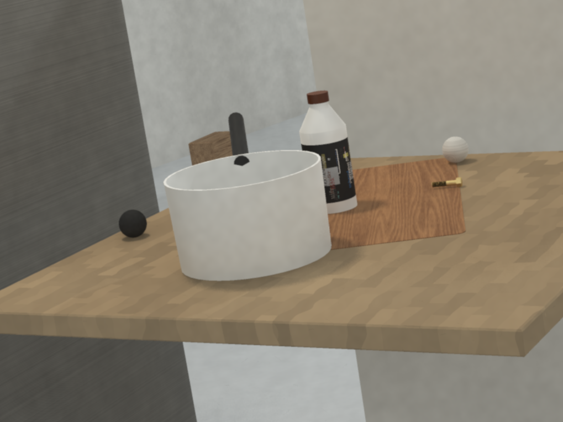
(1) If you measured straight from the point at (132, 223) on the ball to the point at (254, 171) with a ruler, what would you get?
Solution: Approximately 0.22 m.
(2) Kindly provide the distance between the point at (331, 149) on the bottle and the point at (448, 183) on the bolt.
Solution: Approximately 0.18 m.
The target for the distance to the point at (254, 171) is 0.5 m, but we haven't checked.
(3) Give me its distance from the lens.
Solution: Approximately 1.89 m.
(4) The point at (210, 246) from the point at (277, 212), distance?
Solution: Approximately 0.09 m.
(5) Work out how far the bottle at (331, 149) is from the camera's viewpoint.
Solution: Approximately 1.95 m.
